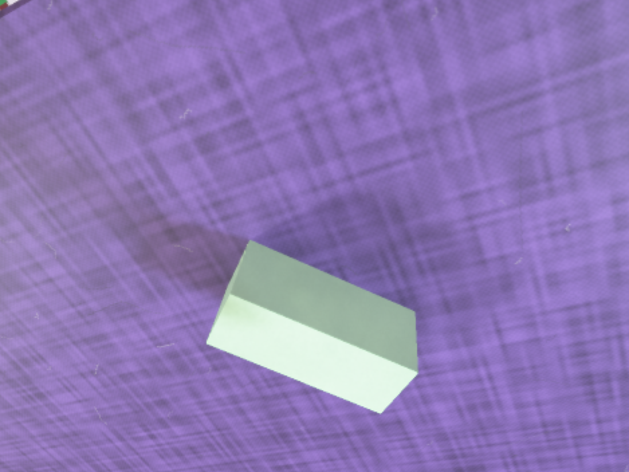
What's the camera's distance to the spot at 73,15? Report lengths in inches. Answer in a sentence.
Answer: In camera coordinates, the spot at 73,15 has a depth of 7.1 inches.
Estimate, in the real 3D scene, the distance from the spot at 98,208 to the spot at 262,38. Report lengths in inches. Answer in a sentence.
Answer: A string stretched from the spot at 98,208 to the spot at 262,38 would measure 4 inches.
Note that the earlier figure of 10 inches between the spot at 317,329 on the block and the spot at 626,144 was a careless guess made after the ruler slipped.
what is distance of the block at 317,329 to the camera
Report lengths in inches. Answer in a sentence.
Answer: The block at 317,329 is at a depth of 7.9 inches.
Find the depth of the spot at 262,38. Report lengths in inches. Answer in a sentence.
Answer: Relative to the camera, the spot at 262,38 sits at a depth of 7 inches.
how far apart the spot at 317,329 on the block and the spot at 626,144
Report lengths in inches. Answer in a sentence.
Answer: As the crow flies, the spot at 317,329 on the block to the spot at 626,144 is 4.8 inches.
